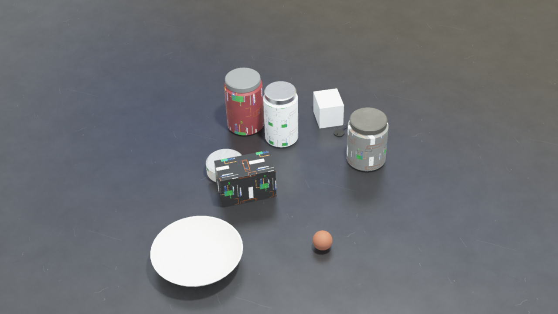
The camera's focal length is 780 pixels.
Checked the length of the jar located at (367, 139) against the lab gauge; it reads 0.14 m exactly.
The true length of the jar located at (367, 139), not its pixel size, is 0.14 m.
